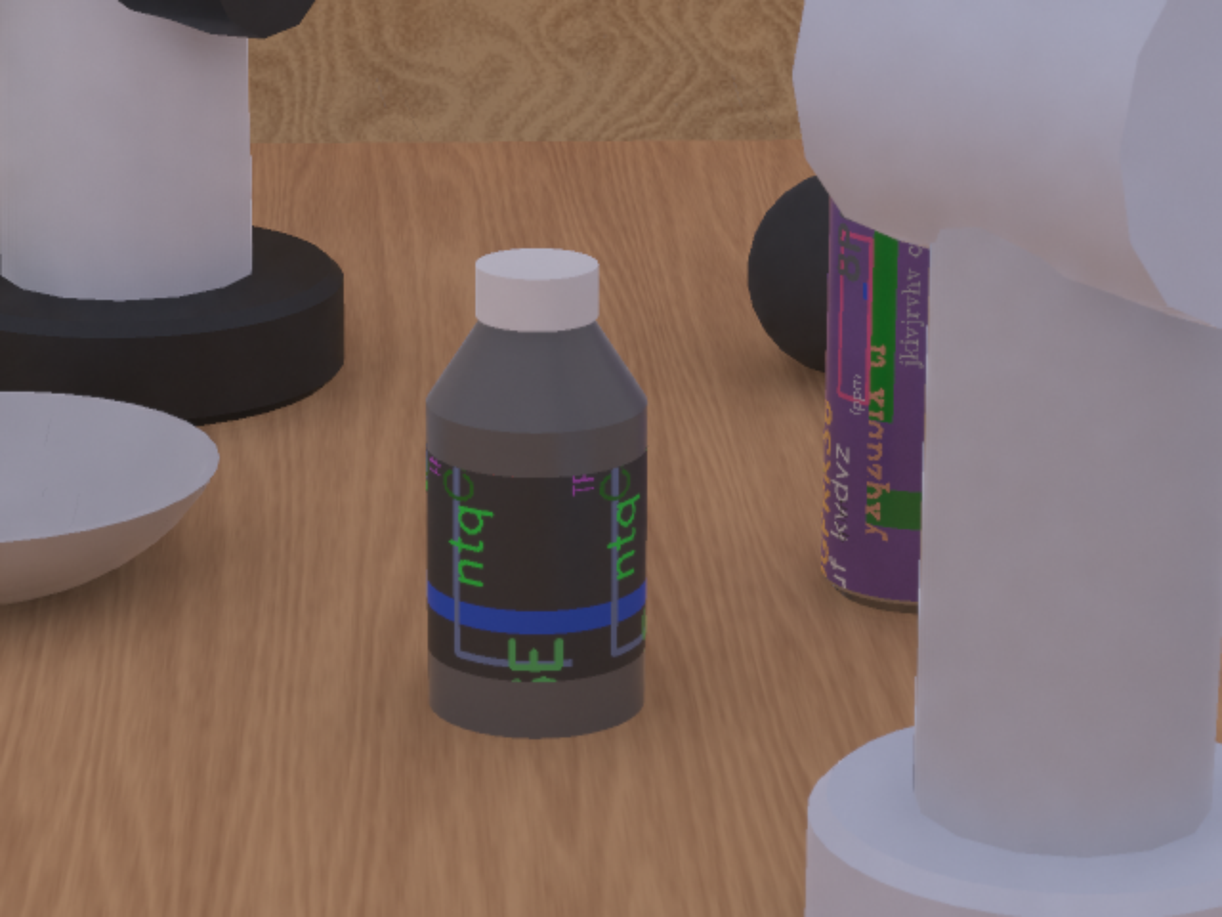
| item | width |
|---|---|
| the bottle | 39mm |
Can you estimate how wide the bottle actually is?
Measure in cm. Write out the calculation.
Real size = 3.9 cm (your figure)
There's nothing to calculate: the width is 3.9 cm.
